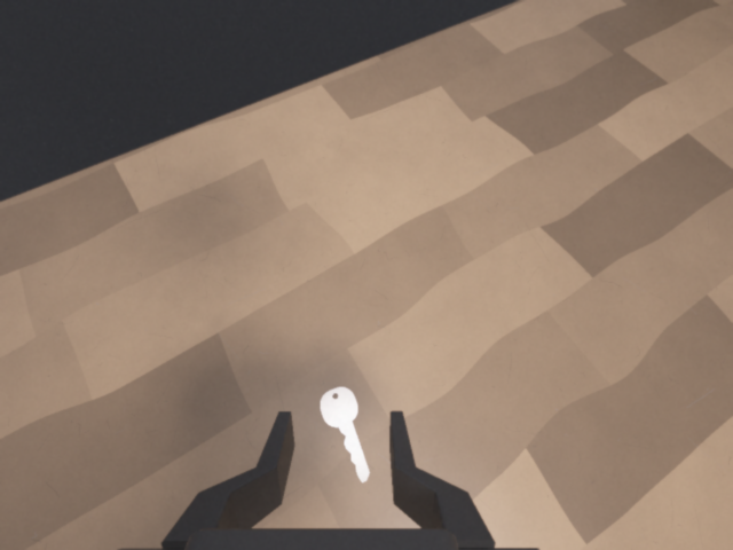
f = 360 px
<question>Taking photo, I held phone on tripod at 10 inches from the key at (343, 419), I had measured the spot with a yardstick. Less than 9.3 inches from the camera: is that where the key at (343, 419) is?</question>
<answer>no</answer>
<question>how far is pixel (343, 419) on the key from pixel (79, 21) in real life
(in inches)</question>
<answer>98.8 inches</answer>
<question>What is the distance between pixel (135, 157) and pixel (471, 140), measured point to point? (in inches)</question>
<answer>13 inches</answer>
